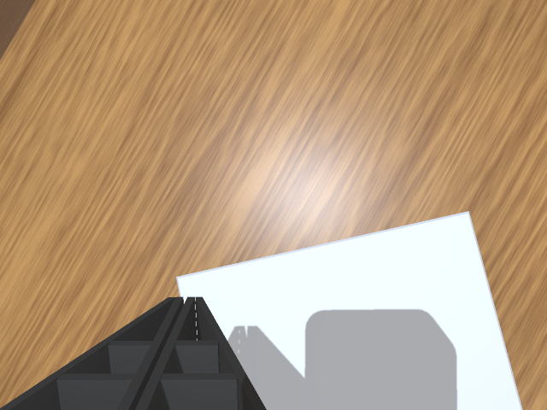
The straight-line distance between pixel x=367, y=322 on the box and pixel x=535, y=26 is 17.6 centimetres.
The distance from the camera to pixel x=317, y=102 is 25.7 centimetres.
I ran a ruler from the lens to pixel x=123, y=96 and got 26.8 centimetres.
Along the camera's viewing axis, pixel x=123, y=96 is 26.8 centimetres out.
